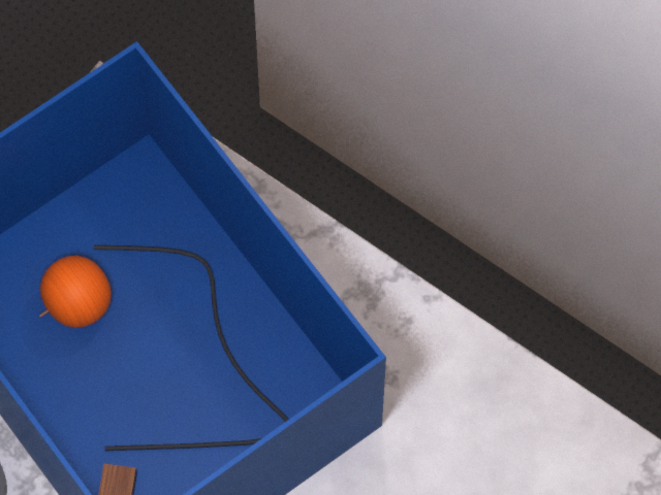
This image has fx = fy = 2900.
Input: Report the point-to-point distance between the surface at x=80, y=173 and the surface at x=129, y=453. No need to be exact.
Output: 1 ft
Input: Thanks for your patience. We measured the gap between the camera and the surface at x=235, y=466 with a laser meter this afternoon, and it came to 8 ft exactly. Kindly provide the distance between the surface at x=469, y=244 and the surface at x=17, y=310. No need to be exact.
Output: 3 ft
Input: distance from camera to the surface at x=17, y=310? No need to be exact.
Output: 9 ft
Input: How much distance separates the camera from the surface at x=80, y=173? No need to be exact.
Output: 9 ft
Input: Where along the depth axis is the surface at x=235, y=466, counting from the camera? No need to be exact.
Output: 8 ft
